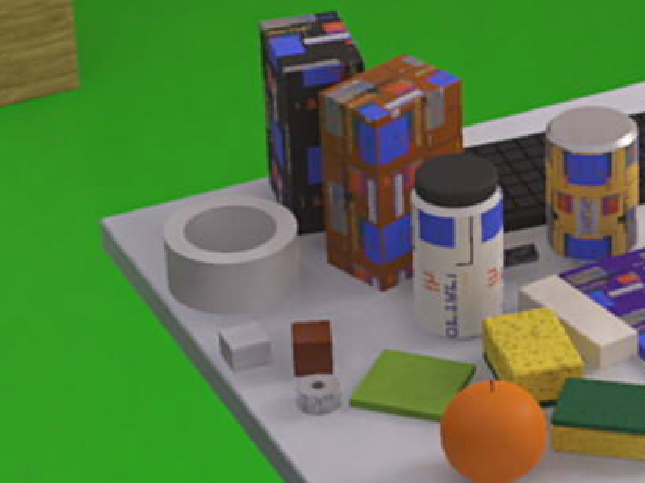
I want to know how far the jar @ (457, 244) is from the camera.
9.4 ft
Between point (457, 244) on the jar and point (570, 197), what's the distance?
0.5 ft
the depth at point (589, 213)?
9.7 ft
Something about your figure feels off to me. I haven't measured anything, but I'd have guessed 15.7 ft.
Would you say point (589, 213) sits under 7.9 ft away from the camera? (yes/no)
no
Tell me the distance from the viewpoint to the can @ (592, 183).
9.7 ft
